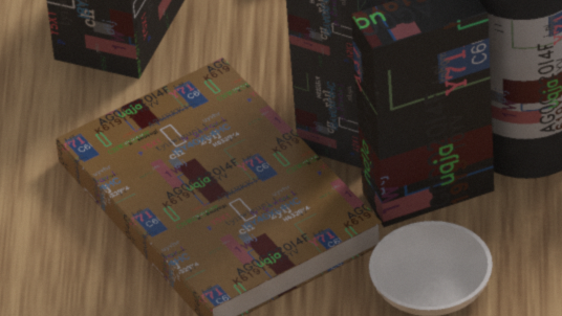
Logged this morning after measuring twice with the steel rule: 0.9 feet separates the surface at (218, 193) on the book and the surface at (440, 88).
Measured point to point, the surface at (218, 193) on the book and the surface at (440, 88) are 0.9 feet apart.
